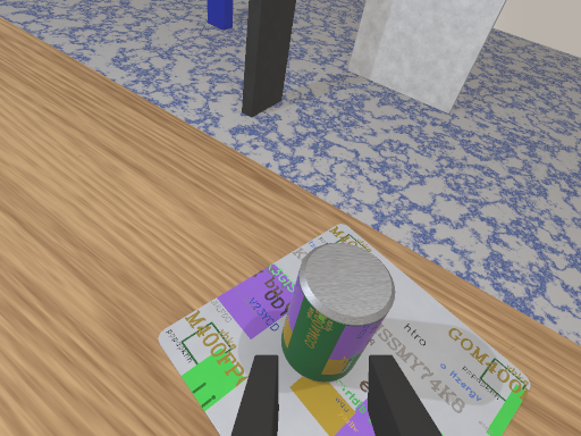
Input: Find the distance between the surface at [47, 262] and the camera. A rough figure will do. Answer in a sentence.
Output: The camera is separated from the surface at [47, 262] by 0.38 m.
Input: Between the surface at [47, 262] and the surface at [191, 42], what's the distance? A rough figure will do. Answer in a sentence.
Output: A string stretched from the surface at [47, 262] to the surface at [191, 42] would measure 2.48 m.
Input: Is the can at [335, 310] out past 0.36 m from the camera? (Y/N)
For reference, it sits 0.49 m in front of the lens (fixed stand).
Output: Y.
